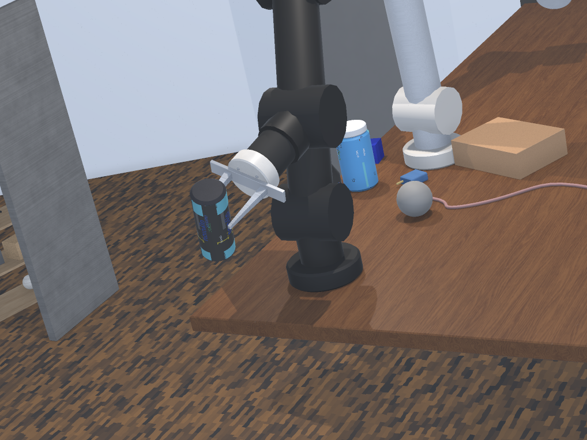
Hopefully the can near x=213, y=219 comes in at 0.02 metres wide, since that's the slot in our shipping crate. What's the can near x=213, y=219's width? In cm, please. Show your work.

Depth: about 180.2 cm
Edge pixels: (195, 223), (230, 216)
Apparent size = sqrt((230 - 195)^2 + (223 - 216)^2) = 36 px
Focal length: about 1240 px
True size = depth * apparent size / focal length = 180.2 * 36 / 1240 = 5.2 cm
